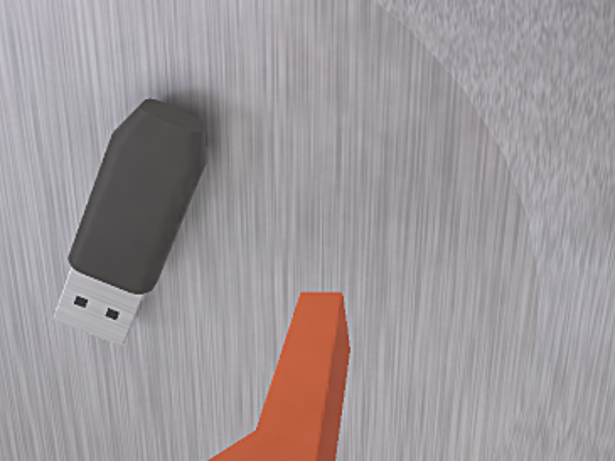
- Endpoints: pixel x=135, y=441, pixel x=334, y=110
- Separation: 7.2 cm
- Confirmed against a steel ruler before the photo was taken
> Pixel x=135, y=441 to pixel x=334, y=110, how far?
I get 7.2 cm.
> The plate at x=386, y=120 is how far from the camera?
The camera is 13.1 cm from the plate at x=386, y=120.
